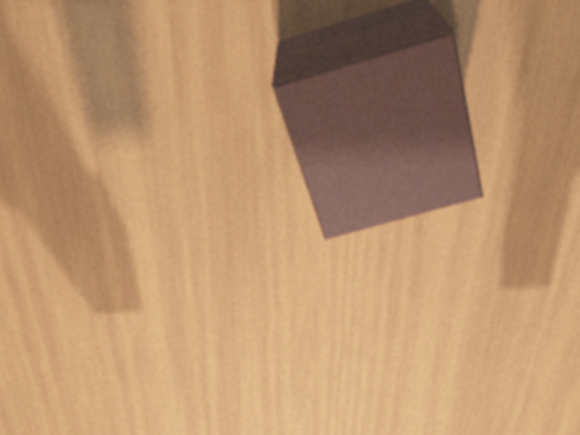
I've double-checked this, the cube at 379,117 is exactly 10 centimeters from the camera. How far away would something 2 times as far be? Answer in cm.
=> 20 centimeters.
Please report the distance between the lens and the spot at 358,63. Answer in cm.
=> Approx. 9.6 centimeters.
